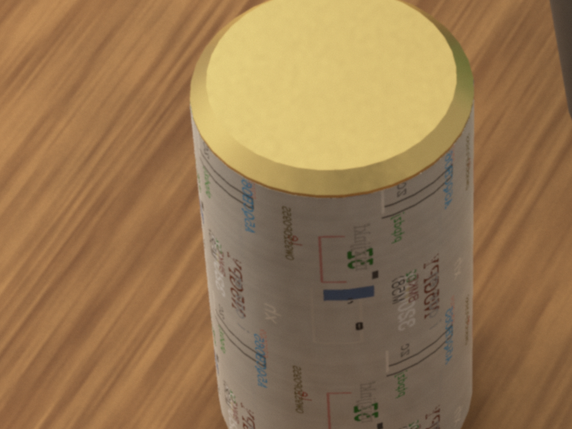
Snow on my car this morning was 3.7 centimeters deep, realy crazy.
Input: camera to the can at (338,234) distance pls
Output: 68.4 centimeters
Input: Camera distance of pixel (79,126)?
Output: 85.2 centimeters
